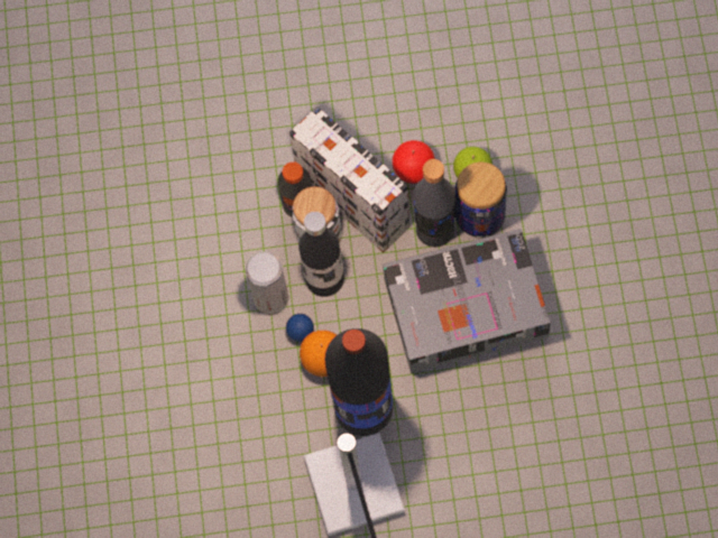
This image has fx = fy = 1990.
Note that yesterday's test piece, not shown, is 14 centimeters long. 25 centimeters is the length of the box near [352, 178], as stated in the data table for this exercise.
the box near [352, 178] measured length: 25 centimeters
